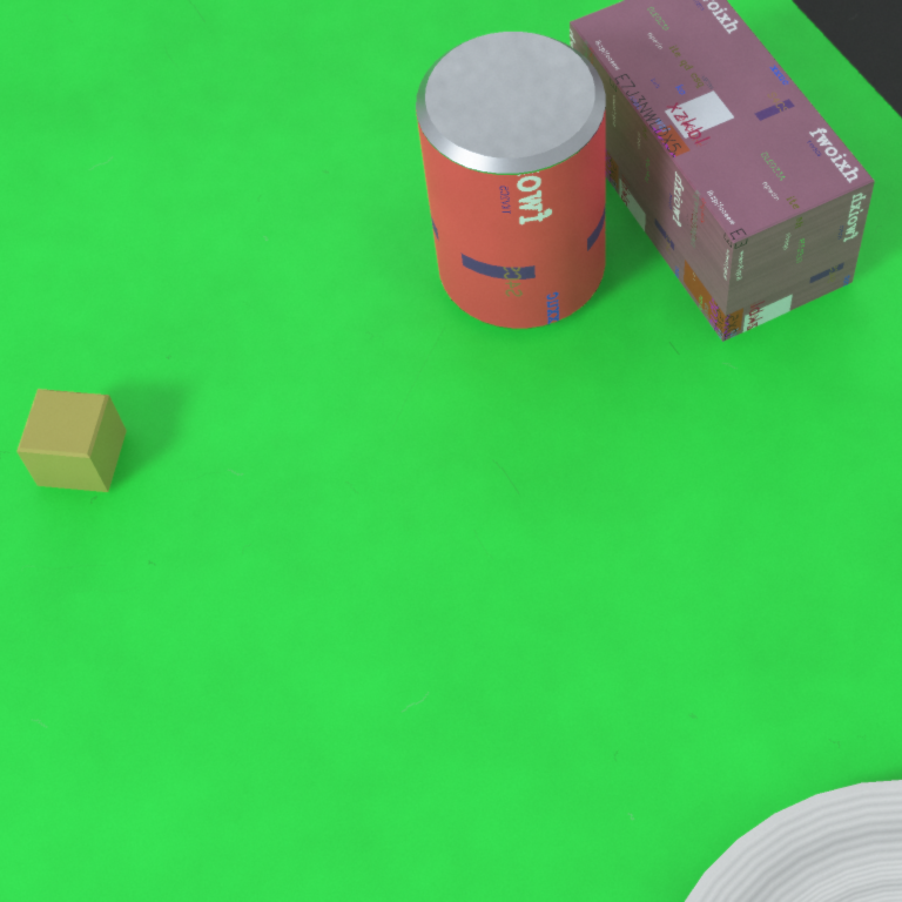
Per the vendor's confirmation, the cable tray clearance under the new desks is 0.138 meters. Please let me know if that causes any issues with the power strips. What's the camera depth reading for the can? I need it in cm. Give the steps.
Physical span ≈ 7.1 cm
Edges: (426, 180), (605, 180)
Span in the image = 605 − 426 = 179 px
Focal length ≈ 1620 px
Depth = focal length × physical span / span in the image = 1620 × 7.1 / 179 = 64.3 cm
